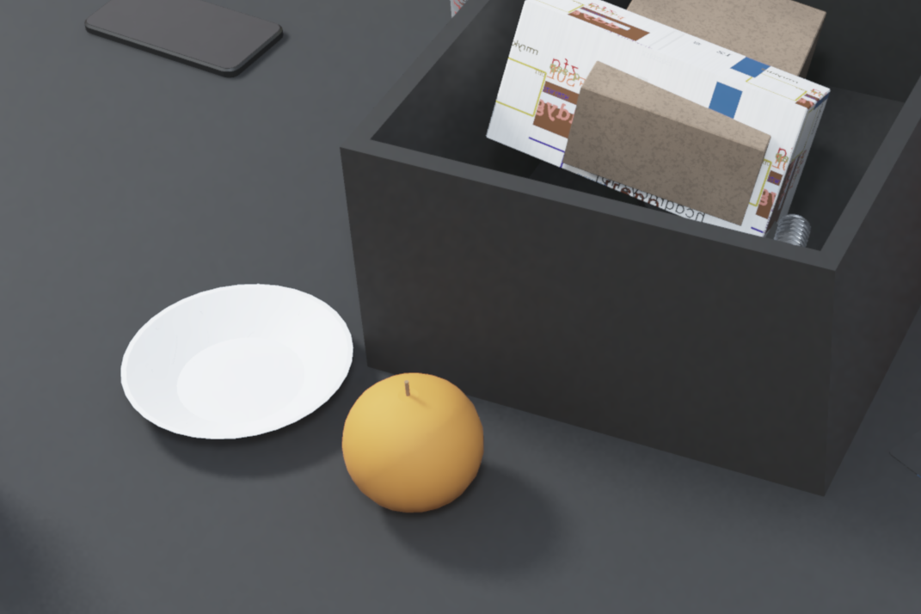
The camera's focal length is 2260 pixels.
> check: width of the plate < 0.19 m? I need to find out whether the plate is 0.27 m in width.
Yes
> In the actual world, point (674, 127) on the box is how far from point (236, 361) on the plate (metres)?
0.32 m
